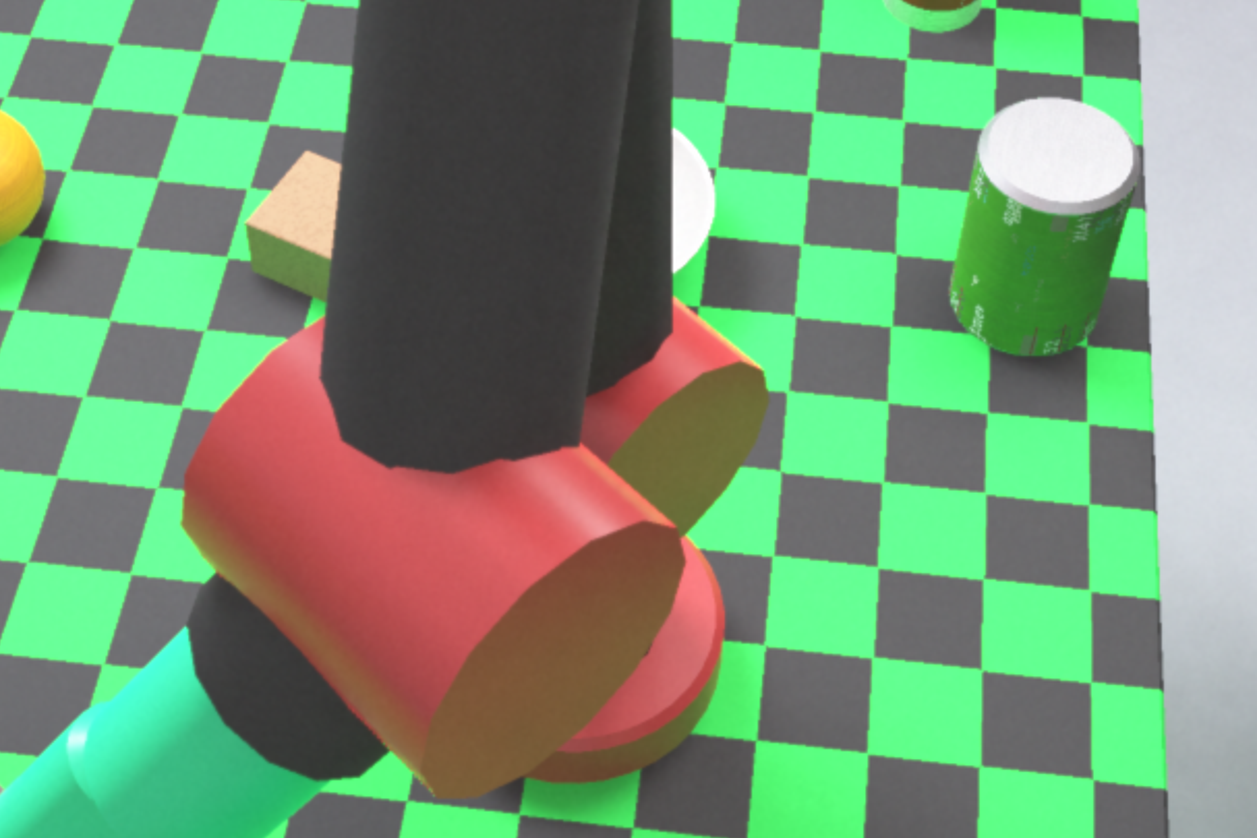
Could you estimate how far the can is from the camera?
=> roughly 40 inches
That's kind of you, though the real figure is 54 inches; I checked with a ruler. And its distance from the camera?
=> 54 inches
